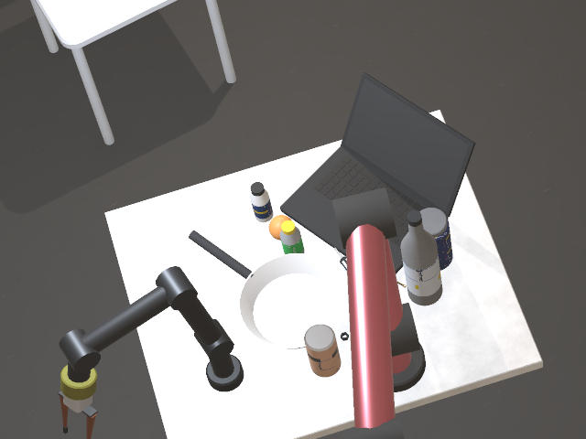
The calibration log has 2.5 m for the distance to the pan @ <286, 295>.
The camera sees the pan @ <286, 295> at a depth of 2.5 m.
